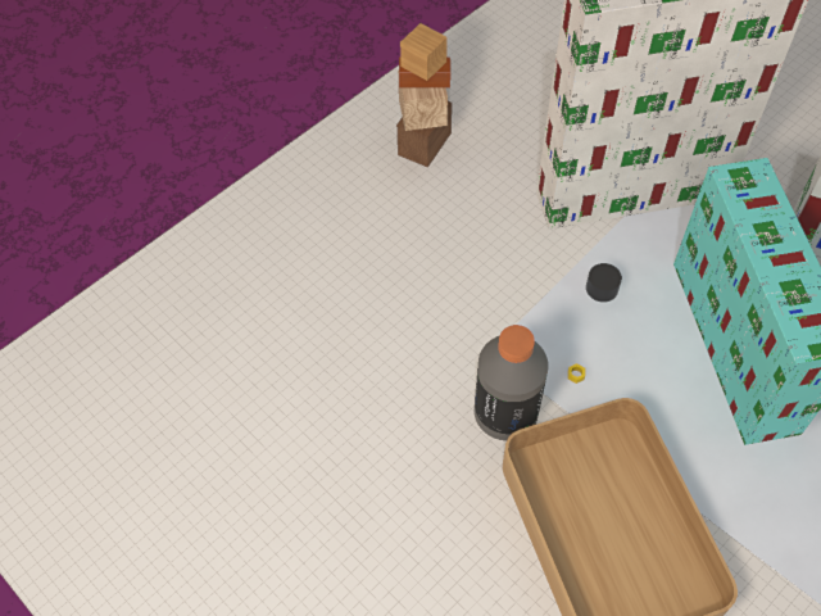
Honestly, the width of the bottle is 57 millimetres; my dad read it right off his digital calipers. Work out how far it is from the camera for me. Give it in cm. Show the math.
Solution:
Physical size ≈ 5.7 cm, as given
Edge pixels: (478, 377), (542, 388)
Size in the image = √((542 − 478)² + (388 − 377)²) = 65 px
Focal length ≈ 1020 px
Depth = focal length × physical size / size in the image = 1020 × 5.7 / 65 = 89.4 cm
